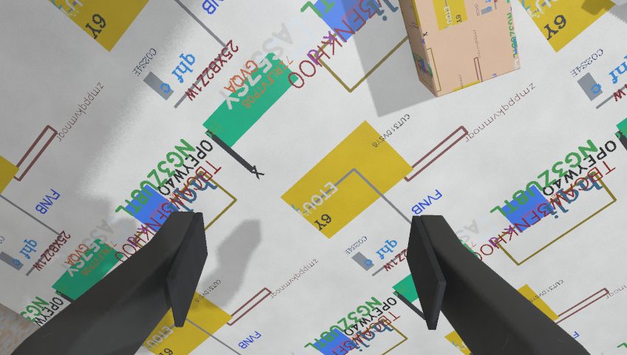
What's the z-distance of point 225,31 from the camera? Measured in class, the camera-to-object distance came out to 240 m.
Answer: That 240 m doesn't fit this picture. I'd estimate 240 millimeters.
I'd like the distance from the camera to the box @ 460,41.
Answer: 203 millimeters
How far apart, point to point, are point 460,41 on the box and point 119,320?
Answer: 185 millimeters
